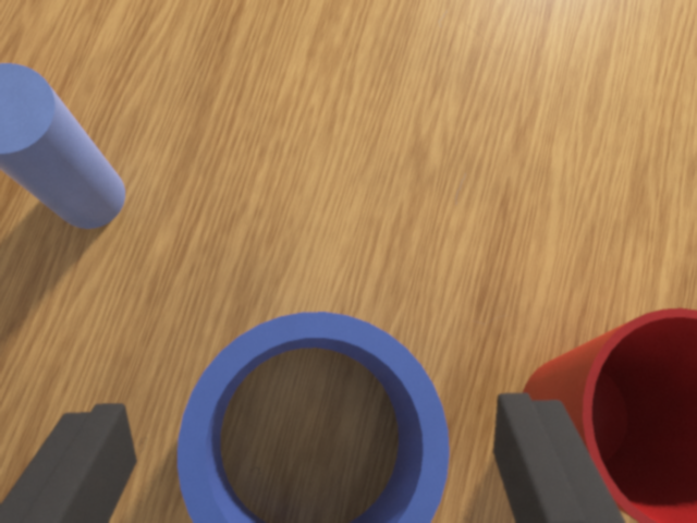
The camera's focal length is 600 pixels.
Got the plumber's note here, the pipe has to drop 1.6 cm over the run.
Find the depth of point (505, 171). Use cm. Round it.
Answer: Around 29 cm.
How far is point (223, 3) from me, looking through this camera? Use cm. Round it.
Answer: Around 30 cm.
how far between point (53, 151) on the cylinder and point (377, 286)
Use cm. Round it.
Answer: Around 14 cm.
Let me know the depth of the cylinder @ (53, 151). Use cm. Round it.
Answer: Around 20 cm.
